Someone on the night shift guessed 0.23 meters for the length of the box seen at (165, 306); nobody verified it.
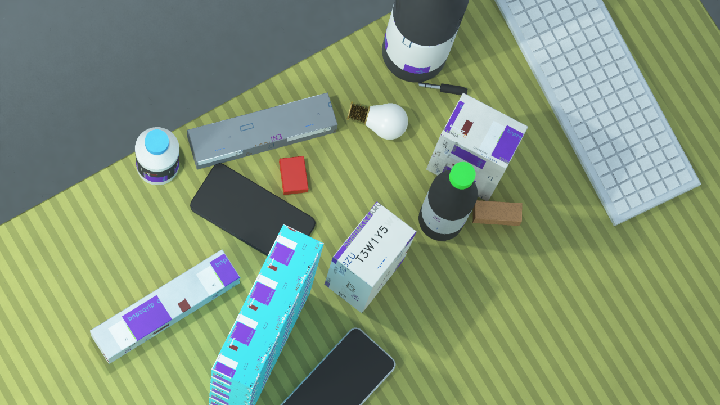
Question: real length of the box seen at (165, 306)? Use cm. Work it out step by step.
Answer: Distance from the camera ~ 276.1 cm
Endpoints: (99, 347), (232, 265)
Apparent span = sqrt((232 - 99)**2 + (347 - 265)**2) = 156 px
Focal length ~ 2180 px
Real span = distance from the camera * apparent span / focal length = 276.1 * 156 / 2180 = 19.8 cm
